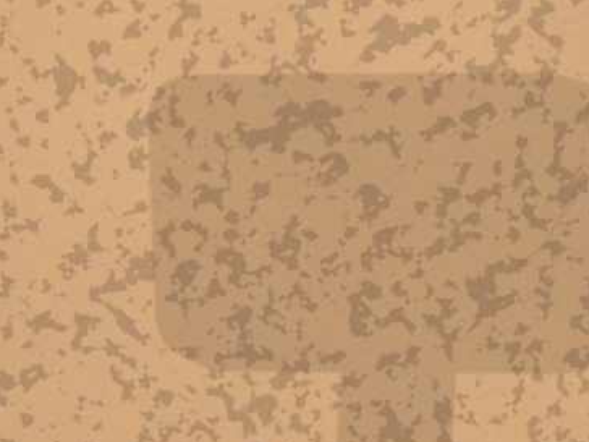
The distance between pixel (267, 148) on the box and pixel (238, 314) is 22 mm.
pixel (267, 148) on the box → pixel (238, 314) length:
22 mm.
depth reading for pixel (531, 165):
80 mm.
